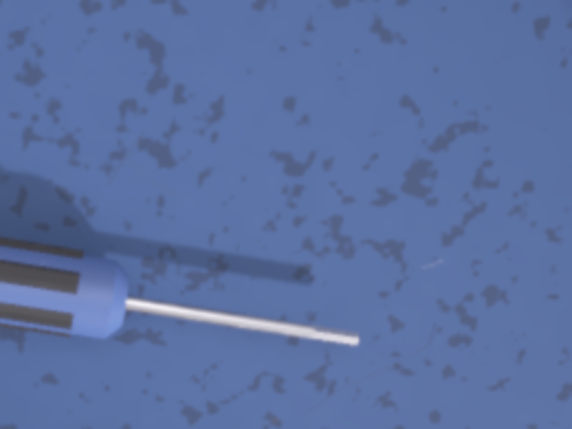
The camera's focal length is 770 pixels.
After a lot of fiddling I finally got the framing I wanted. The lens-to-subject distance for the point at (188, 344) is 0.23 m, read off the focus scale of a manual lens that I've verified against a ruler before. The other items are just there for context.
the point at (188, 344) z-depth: 0.23 m.
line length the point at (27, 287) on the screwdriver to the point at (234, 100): 0.08 m.
